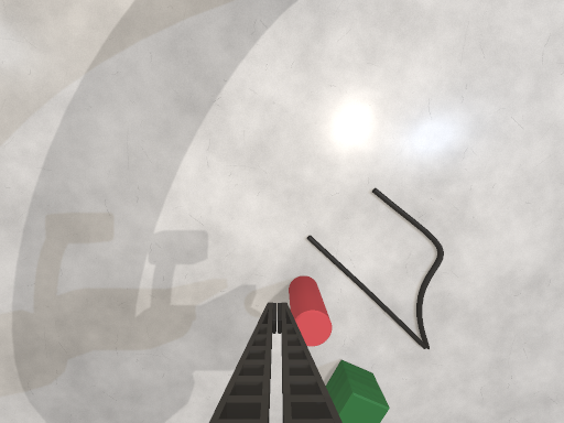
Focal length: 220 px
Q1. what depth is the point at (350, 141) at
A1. 0.189 metres

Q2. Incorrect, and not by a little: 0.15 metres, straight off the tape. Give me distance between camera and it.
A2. 0.15 metres

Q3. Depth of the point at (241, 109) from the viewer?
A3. 0.146 metres

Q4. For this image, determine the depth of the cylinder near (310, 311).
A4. 0.12 metres

